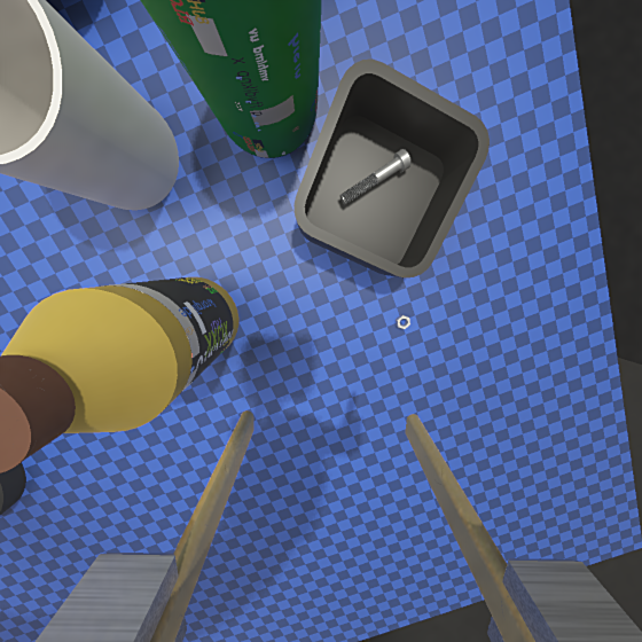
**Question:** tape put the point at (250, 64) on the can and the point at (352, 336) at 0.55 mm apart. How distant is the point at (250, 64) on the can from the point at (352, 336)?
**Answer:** I think there's been a mix-up: it looks like 164 mm, not 0.55 mm.

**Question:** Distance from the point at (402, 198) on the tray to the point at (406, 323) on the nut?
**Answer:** 93 mm

